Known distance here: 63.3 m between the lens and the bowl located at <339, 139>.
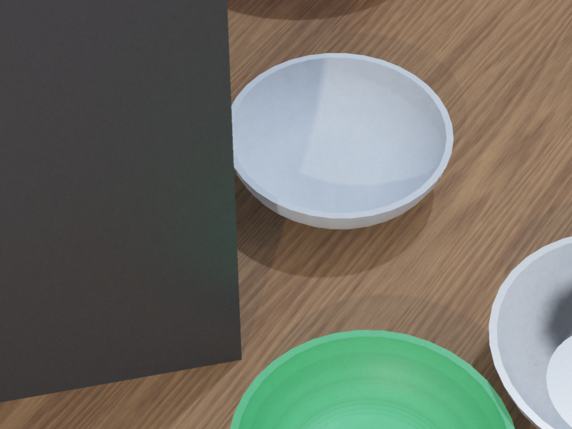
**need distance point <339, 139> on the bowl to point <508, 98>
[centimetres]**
8.7cm

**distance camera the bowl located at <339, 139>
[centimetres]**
About 63.3cm, going by the photo. Is 63.3 m a typo?

